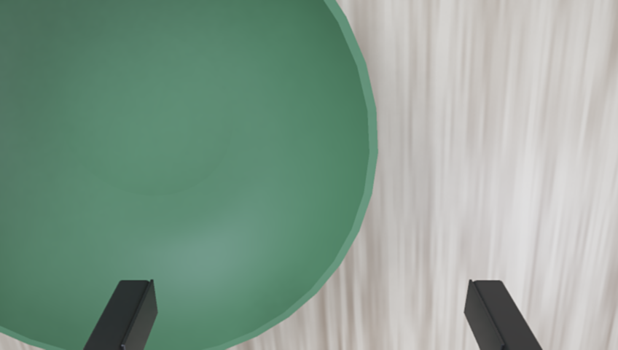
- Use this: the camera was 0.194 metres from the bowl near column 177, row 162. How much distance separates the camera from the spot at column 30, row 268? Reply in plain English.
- It's 0.187 metres away.
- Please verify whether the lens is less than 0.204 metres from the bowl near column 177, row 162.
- yes
